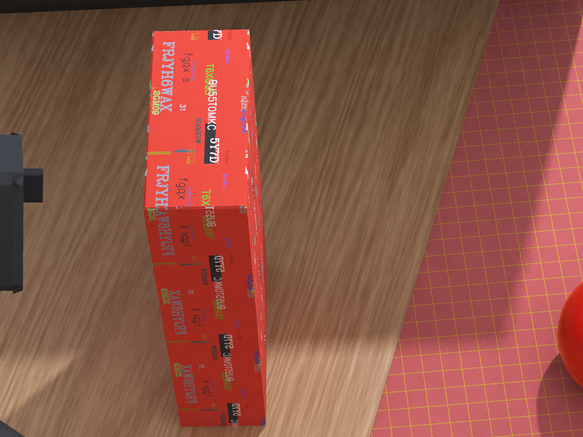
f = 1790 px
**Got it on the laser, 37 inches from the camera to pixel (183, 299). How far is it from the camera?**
37 inches

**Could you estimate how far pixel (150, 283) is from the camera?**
44 inches

